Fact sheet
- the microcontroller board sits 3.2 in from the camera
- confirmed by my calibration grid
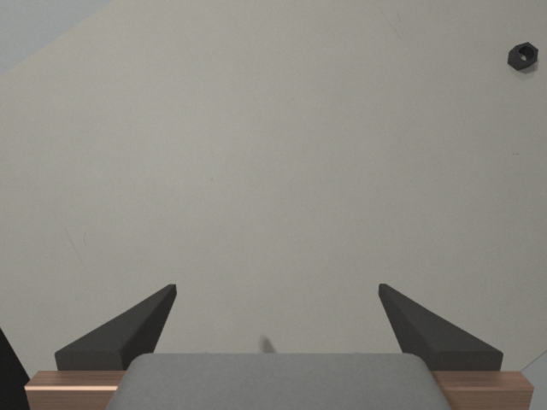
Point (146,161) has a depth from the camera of 8.1 in.
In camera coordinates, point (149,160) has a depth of 8.1 in.
